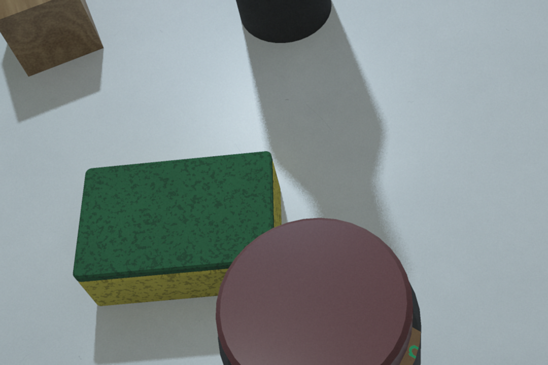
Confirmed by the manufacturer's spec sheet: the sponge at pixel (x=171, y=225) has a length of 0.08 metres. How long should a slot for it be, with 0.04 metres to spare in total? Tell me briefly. That would be 0.12 metres.
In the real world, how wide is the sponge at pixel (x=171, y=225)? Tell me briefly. 0.06 metres wide.
